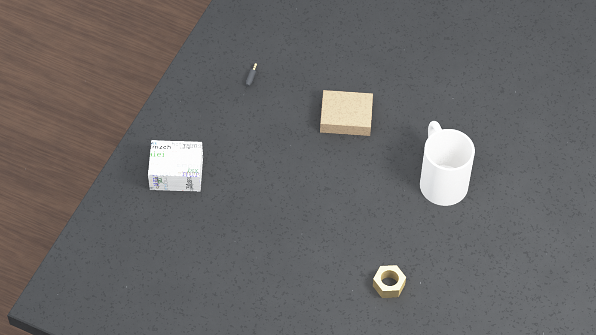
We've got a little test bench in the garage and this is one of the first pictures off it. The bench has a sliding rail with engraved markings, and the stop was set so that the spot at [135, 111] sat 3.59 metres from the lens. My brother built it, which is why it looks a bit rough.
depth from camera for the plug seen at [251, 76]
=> 2.61 metres from the camera.
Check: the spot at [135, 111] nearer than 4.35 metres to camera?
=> Yes.
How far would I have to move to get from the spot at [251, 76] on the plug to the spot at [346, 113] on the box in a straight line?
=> It comes to 0.17 metres.
